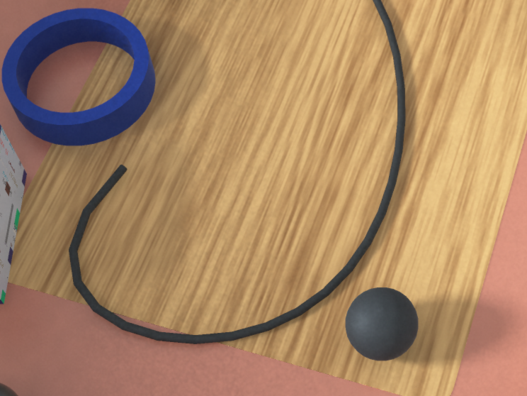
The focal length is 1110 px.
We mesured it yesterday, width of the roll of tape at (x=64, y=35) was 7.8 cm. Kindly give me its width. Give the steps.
Physical span = 7.8 cm (given)
There's nothing to calculate: the width is 7.8 cm.
